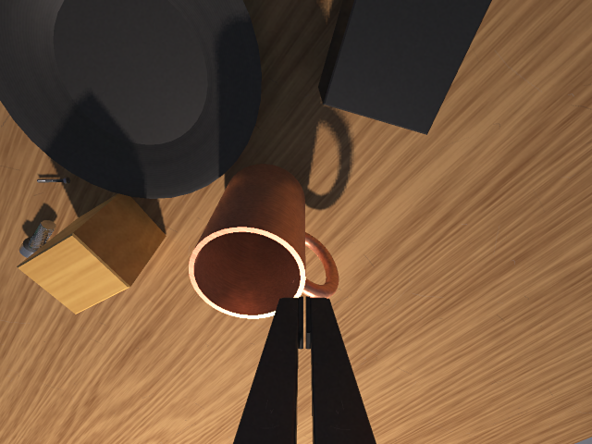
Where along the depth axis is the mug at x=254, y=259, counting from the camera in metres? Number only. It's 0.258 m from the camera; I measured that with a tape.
0.258
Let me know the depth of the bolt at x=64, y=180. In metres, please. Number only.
0.266
